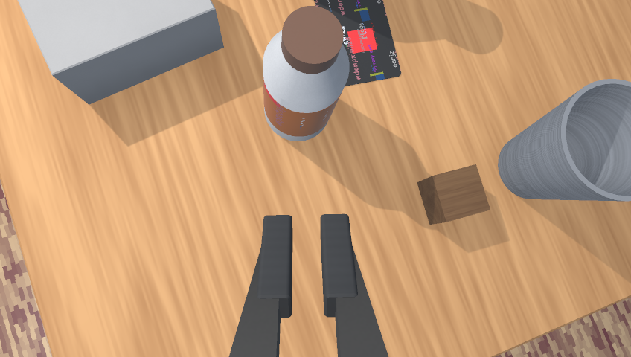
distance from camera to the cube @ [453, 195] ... 0.31 m
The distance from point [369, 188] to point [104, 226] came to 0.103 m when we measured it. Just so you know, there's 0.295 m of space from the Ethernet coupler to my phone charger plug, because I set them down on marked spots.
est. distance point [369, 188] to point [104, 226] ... 0.103 m
